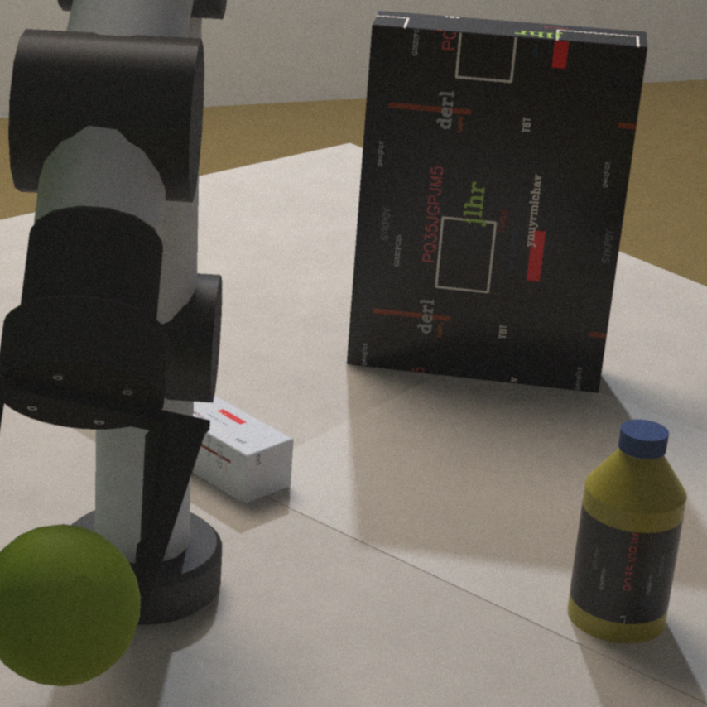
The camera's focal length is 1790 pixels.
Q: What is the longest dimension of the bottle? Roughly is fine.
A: approximately 15cm
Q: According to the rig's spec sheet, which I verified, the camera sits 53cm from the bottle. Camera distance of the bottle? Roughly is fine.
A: 53cm
